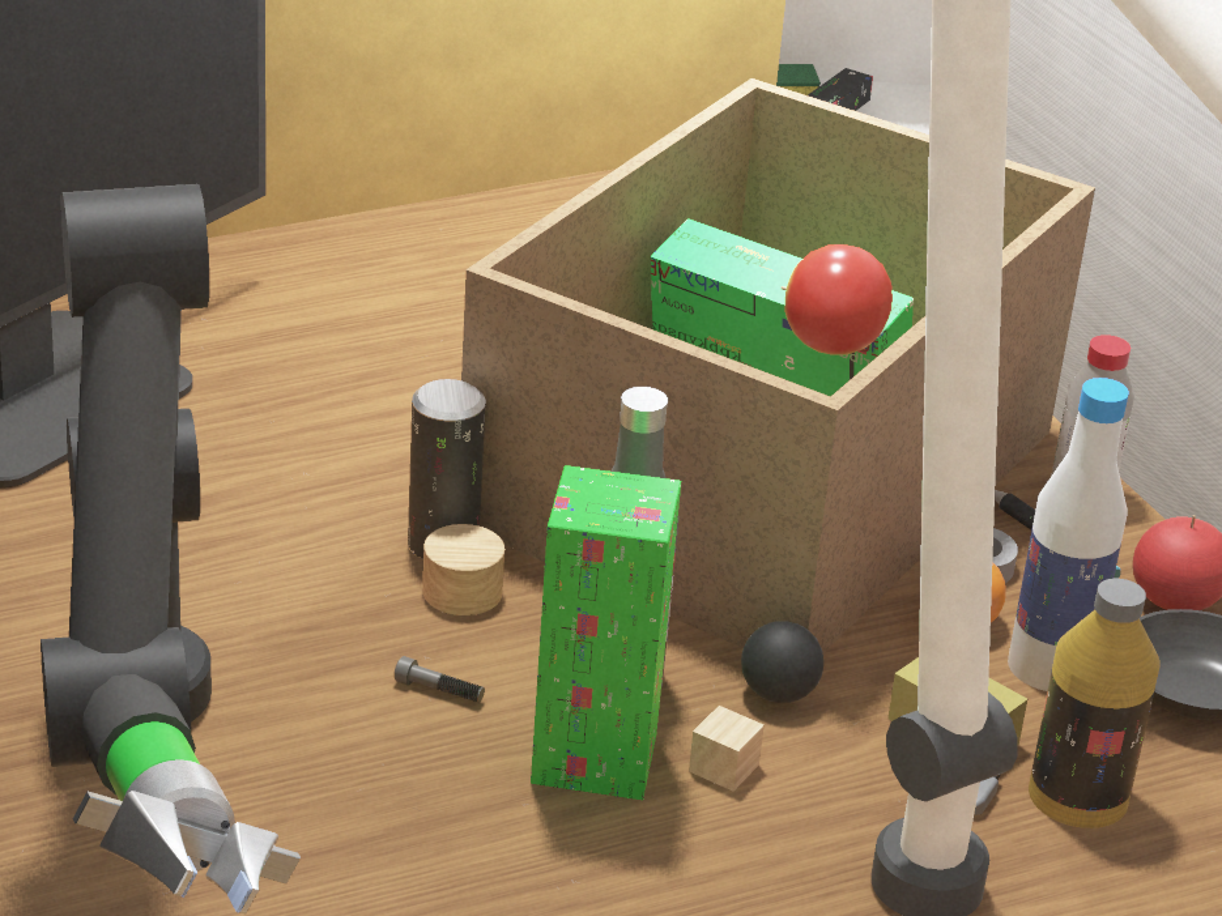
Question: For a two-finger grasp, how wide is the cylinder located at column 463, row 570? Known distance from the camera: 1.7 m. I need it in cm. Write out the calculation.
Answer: Depth ≈ 170.0 cm (your figure)
Opposite edges: (424, 568), (502, 571)
Apparent size = sqrt((502 - 424)^2 + (571 - 568)^2) = 78 px
Focal length ≈ 2770 px
Physical size = depth * apparent size / focal length = 170.0 * 78 / 2770 = 4.8 cm
